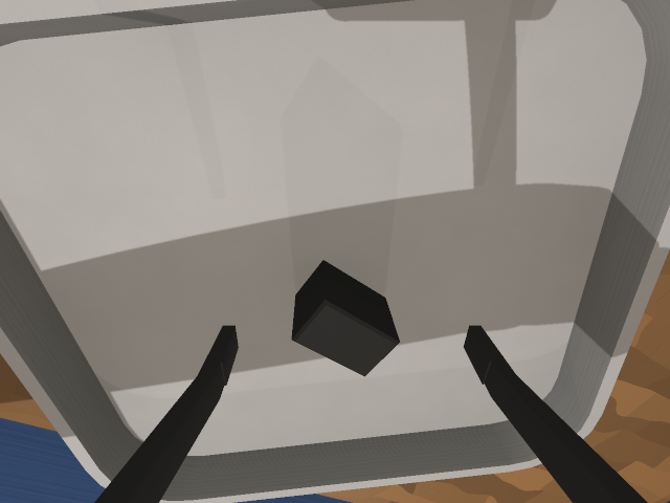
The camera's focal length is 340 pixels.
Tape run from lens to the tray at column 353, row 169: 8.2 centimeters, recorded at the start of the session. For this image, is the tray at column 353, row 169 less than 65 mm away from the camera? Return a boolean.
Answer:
False
